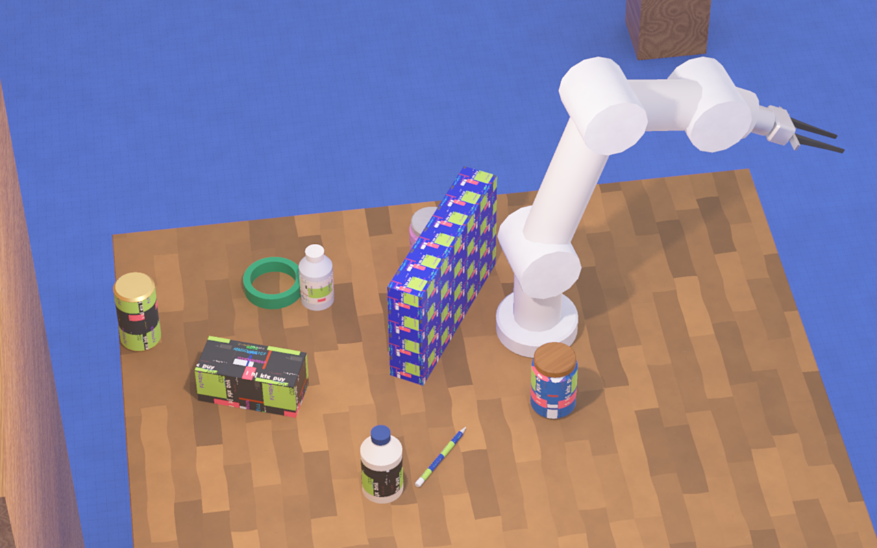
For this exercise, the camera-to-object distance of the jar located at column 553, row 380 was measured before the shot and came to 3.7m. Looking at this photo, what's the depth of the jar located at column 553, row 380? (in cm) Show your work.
Distance ≈ 370.0 cm (given)
No estimate is needed, so the answer is 370.0 cm.
